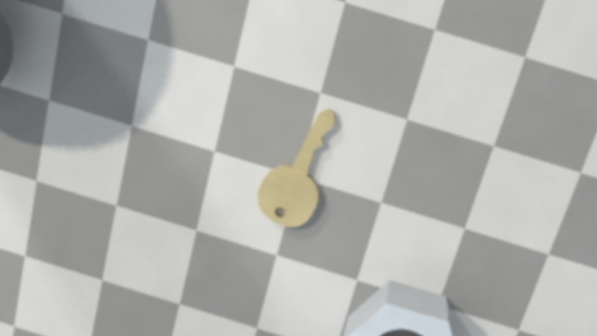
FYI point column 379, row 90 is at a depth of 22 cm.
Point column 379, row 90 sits 22 cm from the camera.
